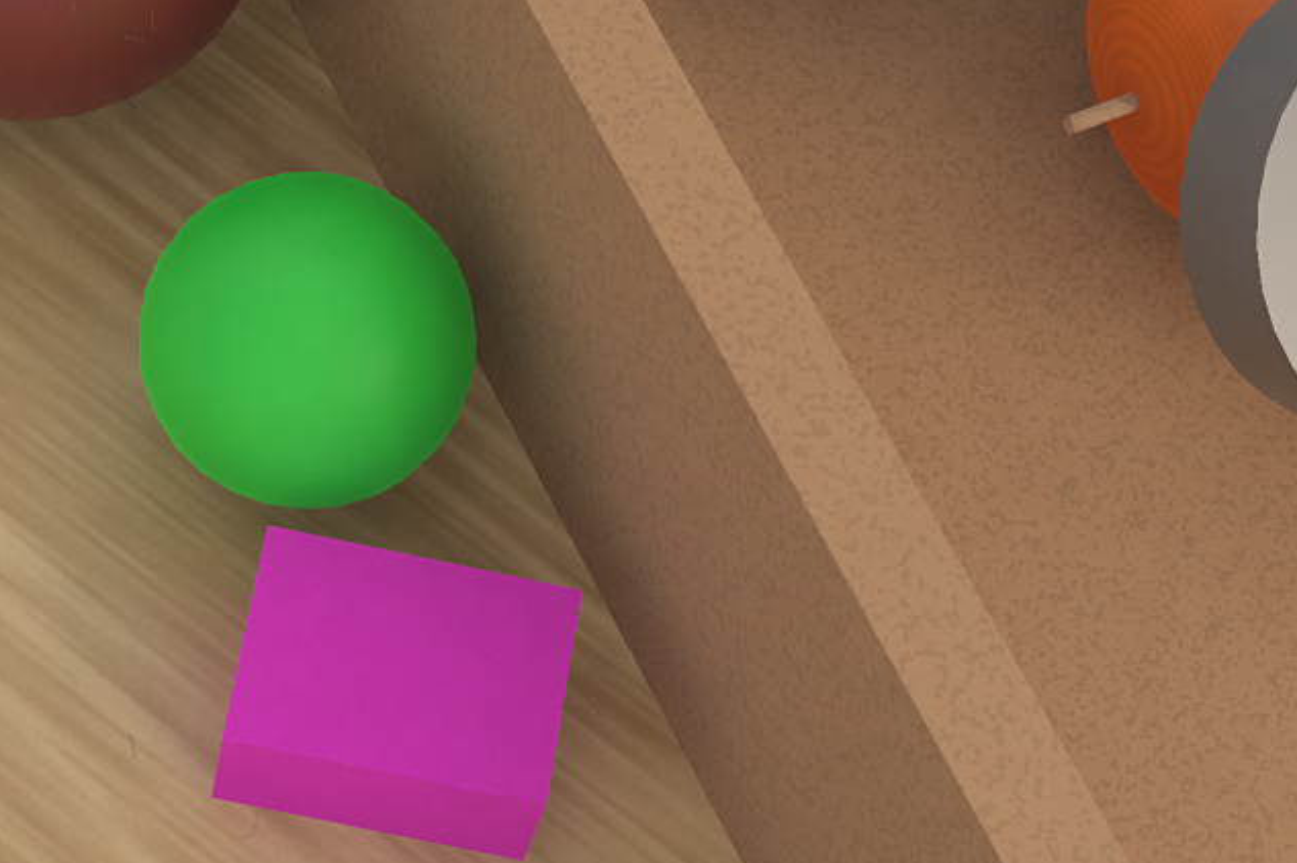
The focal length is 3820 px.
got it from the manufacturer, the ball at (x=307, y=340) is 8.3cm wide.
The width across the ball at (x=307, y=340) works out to 8.3cm.
